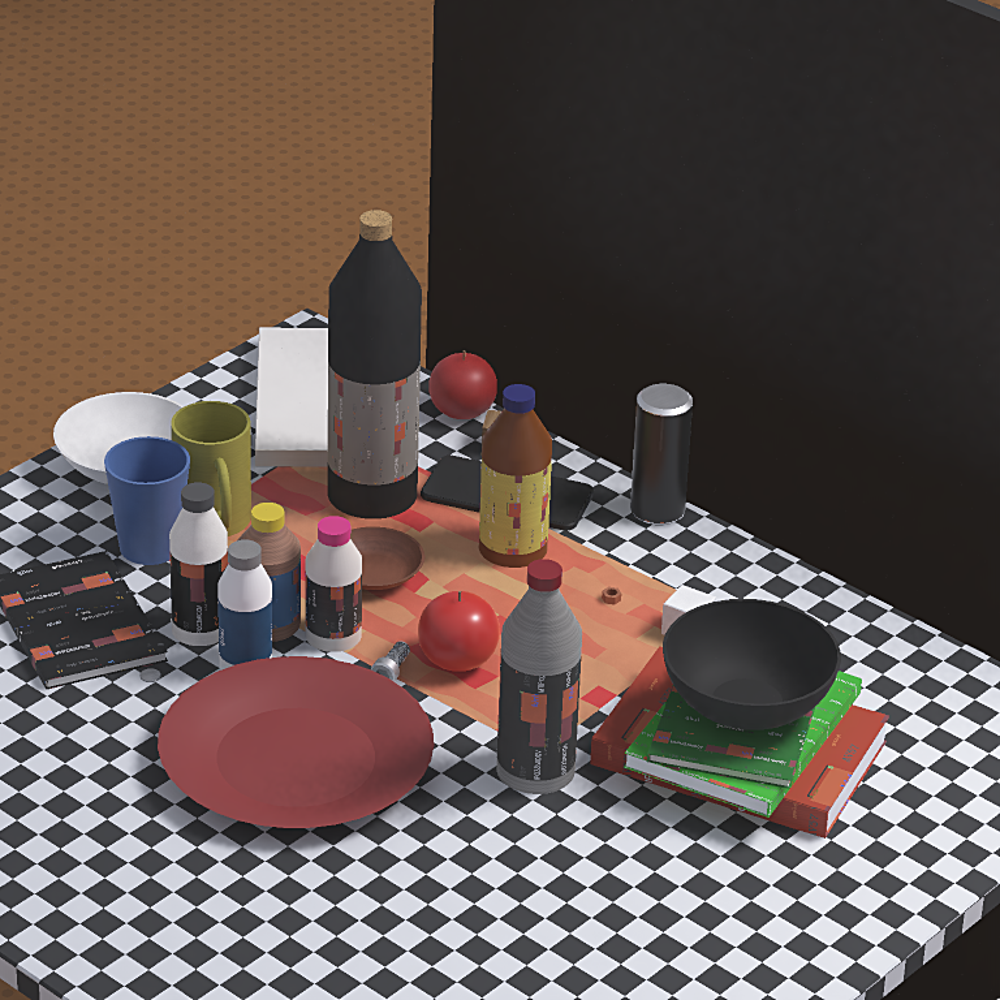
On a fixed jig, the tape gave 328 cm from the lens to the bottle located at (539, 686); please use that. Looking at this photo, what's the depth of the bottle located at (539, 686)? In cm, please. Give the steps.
Depth ≈ 328.0 cm, as given
So the depth is 328.0 cm.
